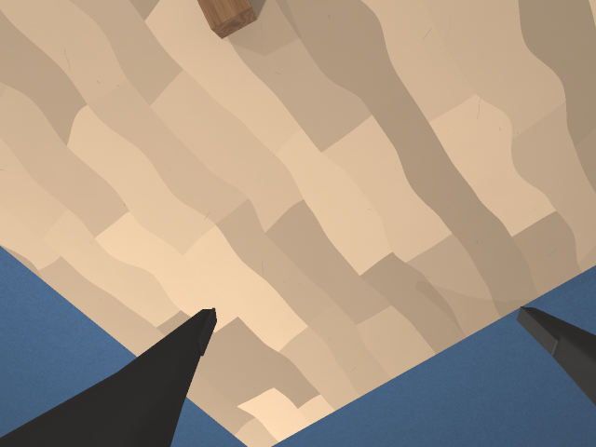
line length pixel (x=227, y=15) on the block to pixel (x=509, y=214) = 203 mm.
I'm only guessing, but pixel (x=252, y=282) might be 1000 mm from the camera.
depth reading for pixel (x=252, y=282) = 220 mm.
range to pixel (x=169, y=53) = 170 mm.
